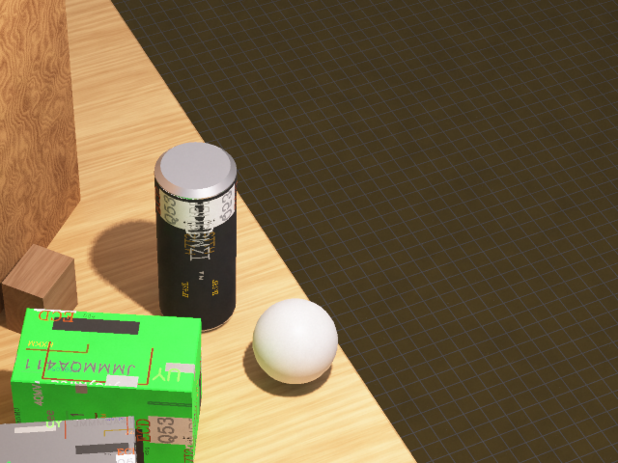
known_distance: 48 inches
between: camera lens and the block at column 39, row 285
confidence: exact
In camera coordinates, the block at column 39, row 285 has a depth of 48 inches.
